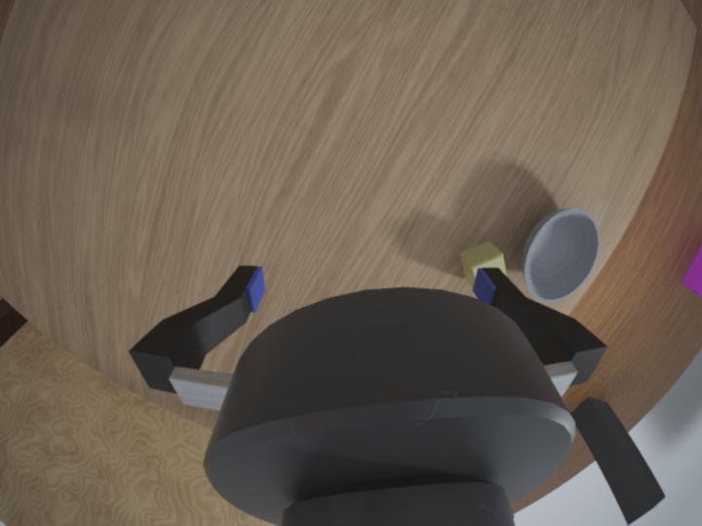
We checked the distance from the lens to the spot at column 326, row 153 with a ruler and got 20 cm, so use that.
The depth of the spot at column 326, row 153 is 20 cm.
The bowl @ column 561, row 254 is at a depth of 23 cm.
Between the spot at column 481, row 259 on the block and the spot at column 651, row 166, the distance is 25 cm.
